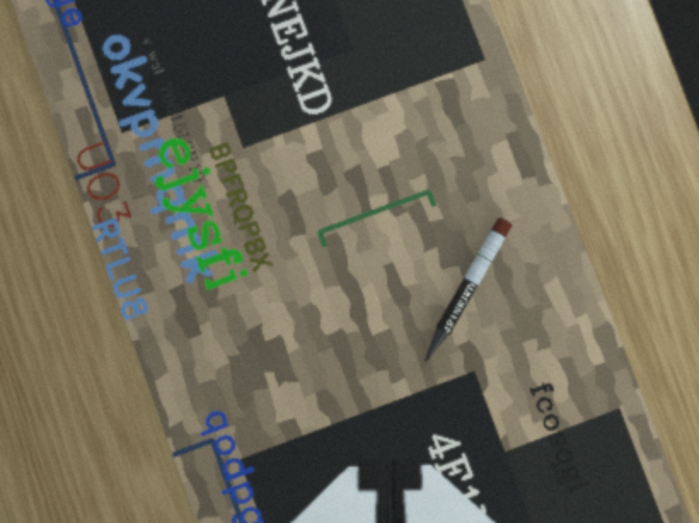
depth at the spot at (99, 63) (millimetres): 497
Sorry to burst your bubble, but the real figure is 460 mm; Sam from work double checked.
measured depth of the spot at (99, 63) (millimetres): 460
